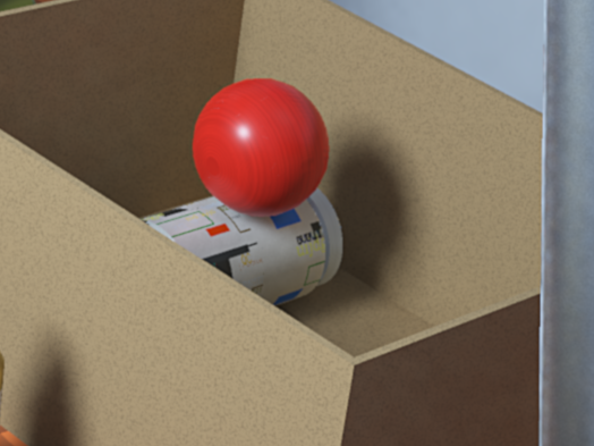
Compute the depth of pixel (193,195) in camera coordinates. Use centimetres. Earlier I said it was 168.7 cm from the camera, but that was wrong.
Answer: 160.4 cm
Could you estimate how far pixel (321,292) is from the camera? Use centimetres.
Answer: 151.9 cm
